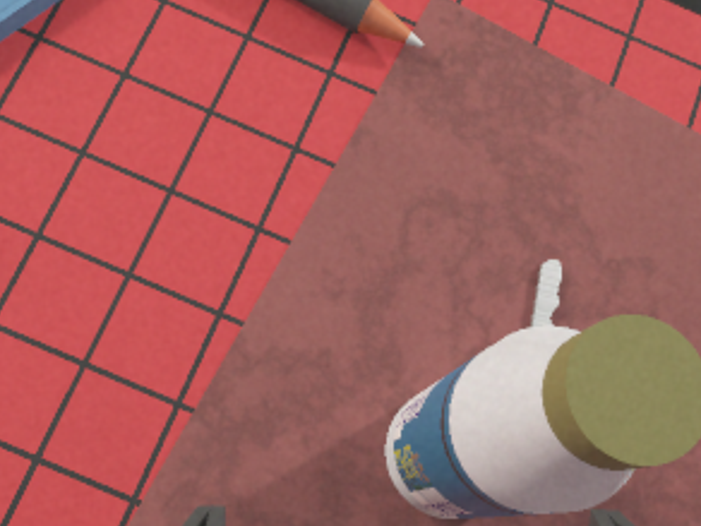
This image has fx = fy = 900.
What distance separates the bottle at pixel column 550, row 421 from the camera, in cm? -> Depth: 18.4 centimeters.
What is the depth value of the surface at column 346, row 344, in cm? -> The surface at column 346, row 344 sits about 31.9 centimeters away.
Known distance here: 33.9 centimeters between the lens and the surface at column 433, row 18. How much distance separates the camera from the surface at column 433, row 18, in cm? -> It's 33.9 centimeters away.
